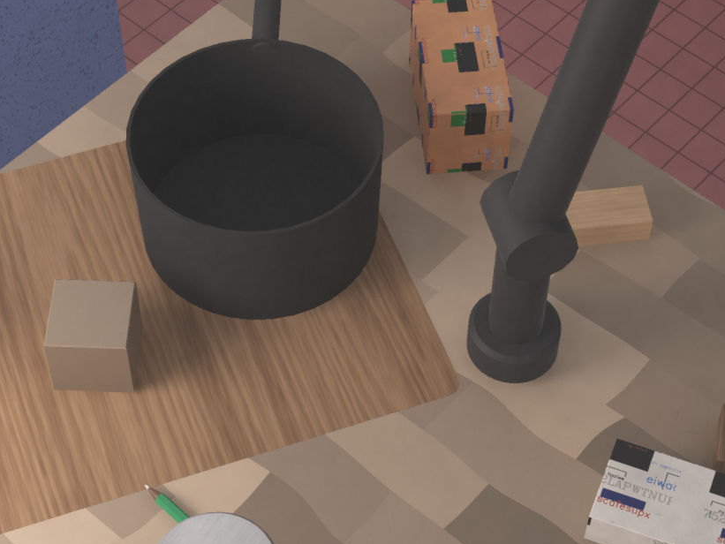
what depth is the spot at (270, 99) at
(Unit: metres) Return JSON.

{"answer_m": 1.51}

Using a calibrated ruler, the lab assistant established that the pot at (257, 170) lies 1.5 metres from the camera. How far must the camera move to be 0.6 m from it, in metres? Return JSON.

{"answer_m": 0.9}

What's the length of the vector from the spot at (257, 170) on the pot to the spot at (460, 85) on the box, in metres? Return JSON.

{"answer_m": 0.18}

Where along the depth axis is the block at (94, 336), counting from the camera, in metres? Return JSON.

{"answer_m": 1.33}

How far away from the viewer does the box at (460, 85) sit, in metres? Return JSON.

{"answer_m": 1.46}

